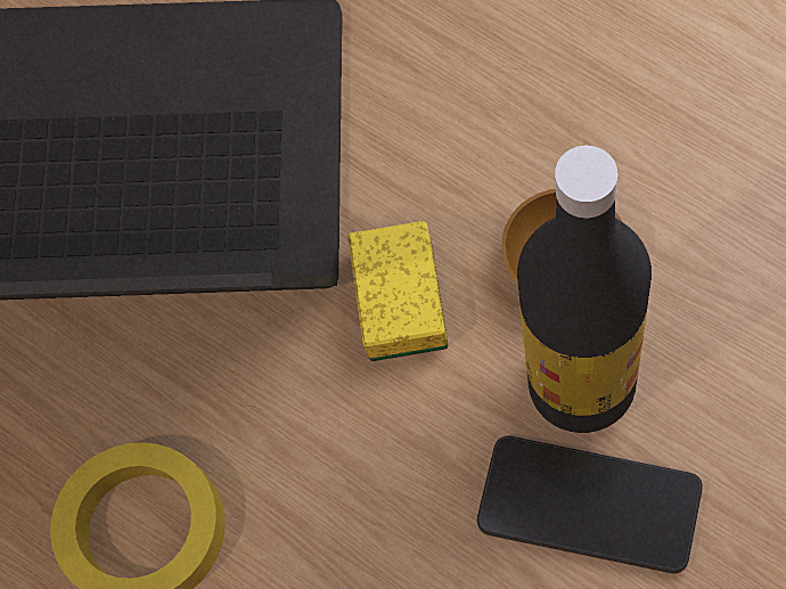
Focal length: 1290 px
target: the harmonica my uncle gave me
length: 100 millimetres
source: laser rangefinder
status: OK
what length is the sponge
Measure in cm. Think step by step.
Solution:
Depth ~ 89.6 cm
Edges: (386, 227), (407, 355)
Size in pixels = sqrt((407 - 386)**2 + (355 - 227)**2) = 130 px
Actual size = depth * size in pixels / focal length = 89.6 * 130 / 1290 = 9.0 cm
